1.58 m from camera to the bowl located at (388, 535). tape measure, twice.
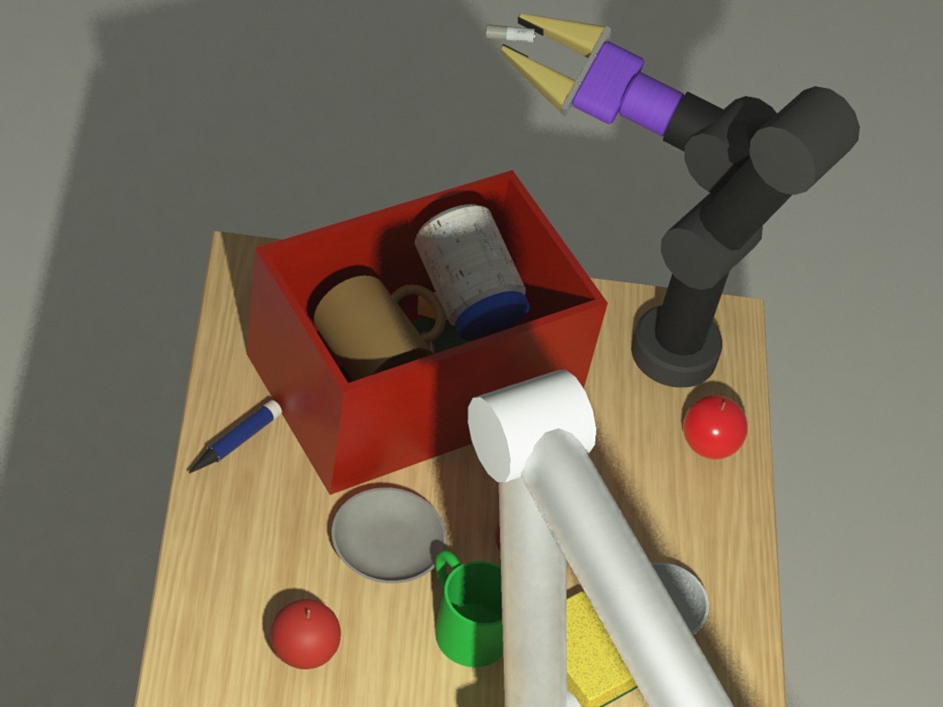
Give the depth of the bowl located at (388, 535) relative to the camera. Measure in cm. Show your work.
Distance from the camera = 158.0 cm (from the question)
There's nothing to calculate: the depth is 158.0 cm.
